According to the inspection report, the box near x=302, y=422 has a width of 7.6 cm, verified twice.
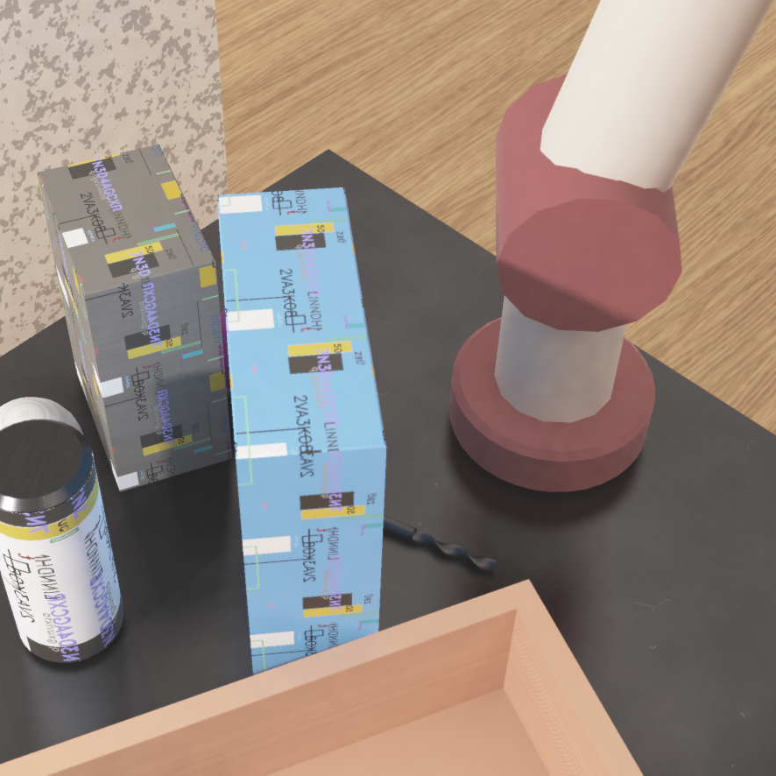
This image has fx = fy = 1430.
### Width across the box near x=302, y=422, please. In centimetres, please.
7.6 cm

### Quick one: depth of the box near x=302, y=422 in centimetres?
73.5 cm

